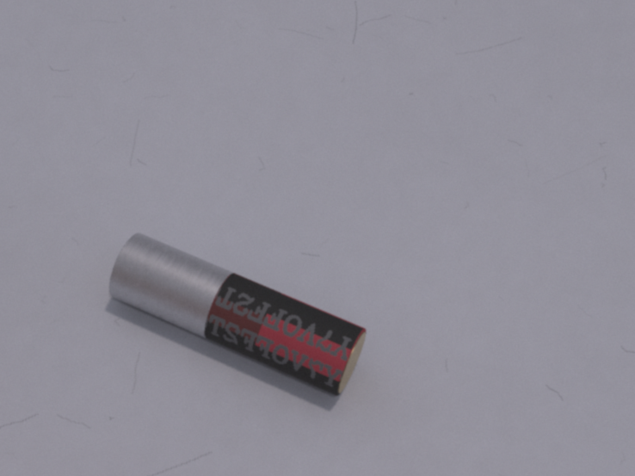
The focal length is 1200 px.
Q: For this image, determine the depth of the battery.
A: 298 millimetres.
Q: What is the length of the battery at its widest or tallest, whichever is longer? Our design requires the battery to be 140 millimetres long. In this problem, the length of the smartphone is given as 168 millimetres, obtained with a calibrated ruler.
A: 66 millimetres.
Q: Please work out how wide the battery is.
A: 18 millimetres.
